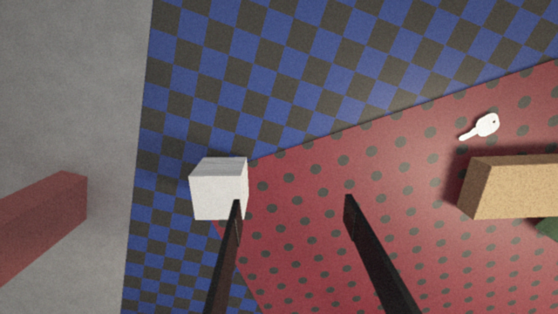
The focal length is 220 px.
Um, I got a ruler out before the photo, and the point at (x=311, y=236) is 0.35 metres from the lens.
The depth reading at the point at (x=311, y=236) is 0.35 metres.
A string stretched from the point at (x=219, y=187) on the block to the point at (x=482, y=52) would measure 0.344 metres.
